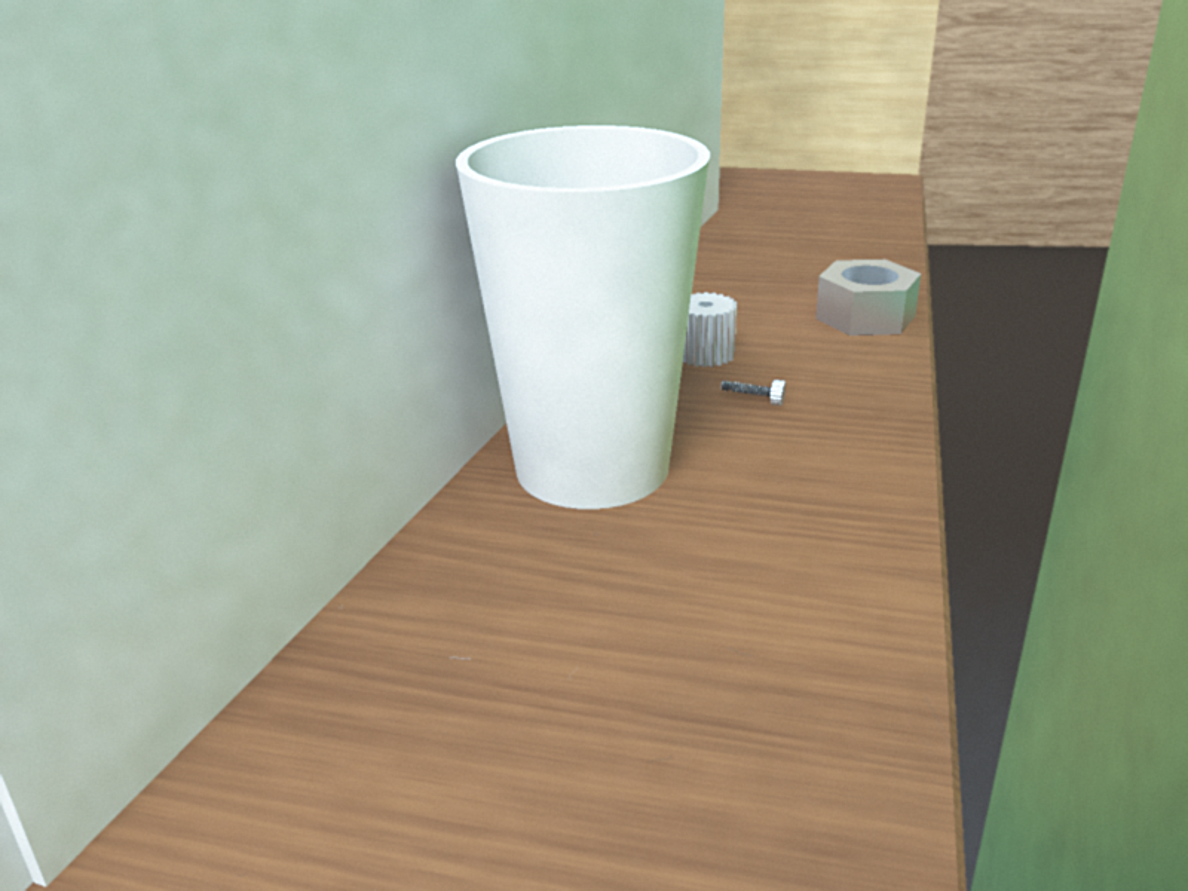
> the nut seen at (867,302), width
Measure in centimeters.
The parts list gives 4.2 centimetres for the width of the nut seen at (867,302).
4.2
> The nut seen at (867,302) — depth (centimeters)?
46.8
